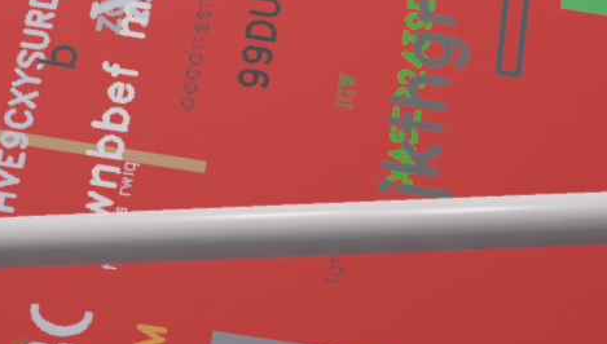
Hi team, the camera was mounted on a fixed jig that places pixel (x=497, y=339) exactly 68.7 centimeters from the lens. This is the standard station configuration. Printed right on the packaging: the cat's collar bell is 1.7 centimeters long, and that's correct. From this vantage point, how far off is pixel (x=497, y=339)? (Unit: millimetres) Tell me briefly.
It's 687 millimetres away.
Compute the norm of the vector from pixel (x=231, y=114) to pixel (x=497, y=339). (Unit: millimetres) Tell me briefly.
123 millimetres
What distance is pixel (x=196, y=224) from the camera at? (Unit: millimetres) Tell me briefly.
Depth: 402 millimetres.
